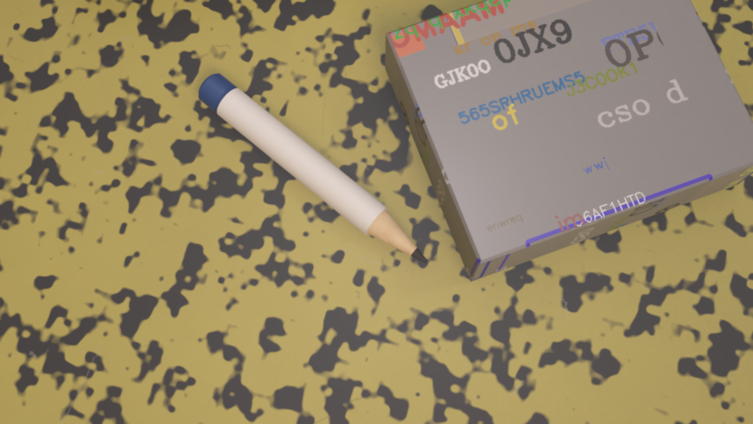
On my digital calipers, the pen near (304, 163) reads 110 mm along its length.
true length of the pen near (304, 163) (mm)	110
